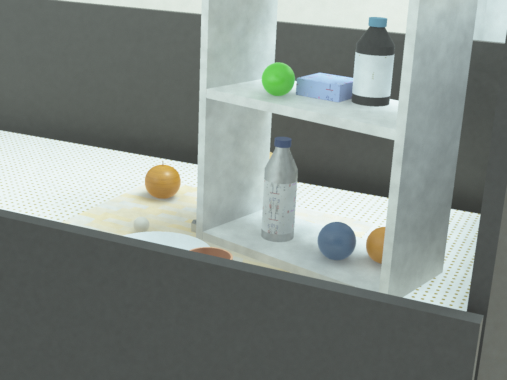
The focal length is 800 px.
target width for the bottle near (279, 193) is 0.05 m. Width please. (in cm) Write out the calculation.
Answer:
Depth ≈ 143.7 cm
Endpoints: (264, 188), (296, 190)
Size in pixels = √((296 − 264)² + (190 − 188)²) = 32 px
Actual size = depth × size in pixels / focal length = 143.7 × 32 / 800 = 5.7 cm
